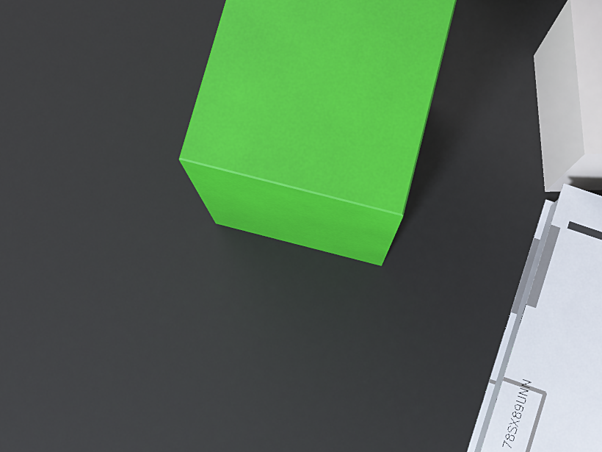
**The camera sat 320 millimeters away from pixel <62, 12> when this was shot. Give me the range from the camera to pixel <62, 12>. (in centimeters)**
32 cm

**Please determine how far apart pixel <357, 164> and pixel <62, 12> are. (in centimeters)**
14.6 cm

